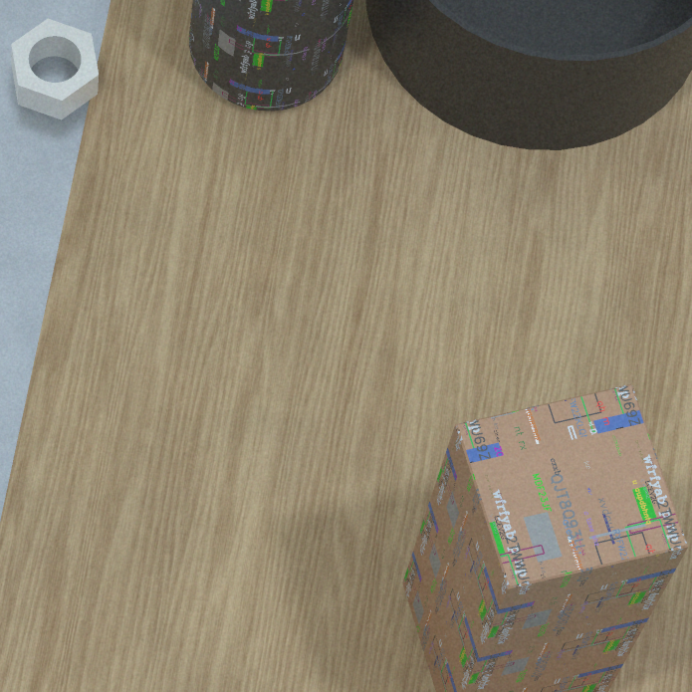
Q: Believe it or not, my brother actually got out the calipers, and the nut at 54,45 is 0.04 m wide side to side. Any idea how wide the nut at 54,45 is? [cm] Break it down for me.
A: Real size ≈ 4.0 cm, as given
No estimate is needed, so the answer is 4.0 cm.
